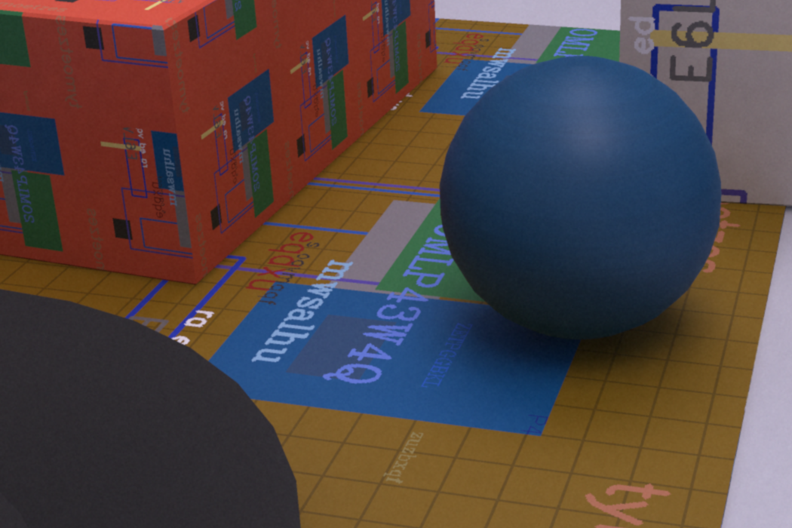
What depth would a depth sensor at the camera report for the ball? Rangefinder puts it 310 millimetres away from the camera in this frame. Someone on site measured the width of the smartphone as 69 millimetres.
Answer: 310 millimetres
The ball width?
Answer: about 63 millimetres
